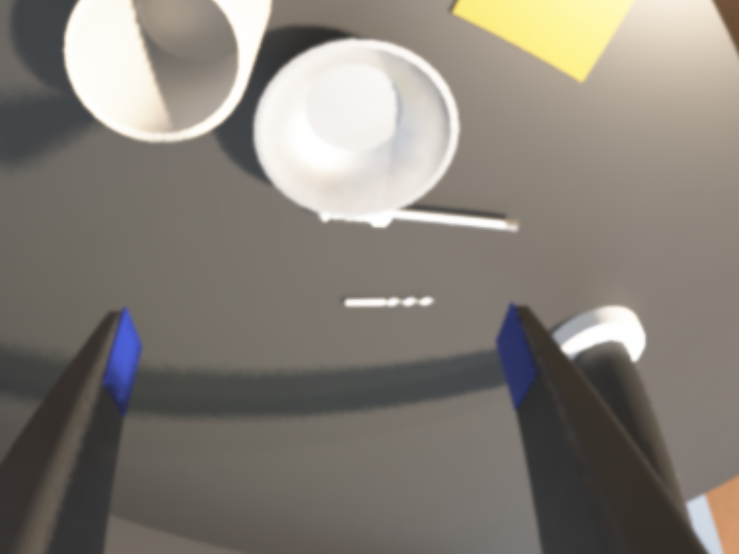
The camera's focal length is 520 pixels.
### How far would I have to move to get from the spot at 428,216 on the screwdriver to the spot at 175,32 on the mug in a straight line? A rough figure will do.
Between the spot at 428,216 on the screwdriver and the spot at 175,32 on the mug, the distance is 17 cm.

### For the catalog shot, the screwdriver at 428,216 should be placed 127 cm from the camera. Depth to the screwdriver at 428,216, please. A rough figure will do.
In camera coordinates, the screwdriver at 428,216 has a depth of 30 cm.

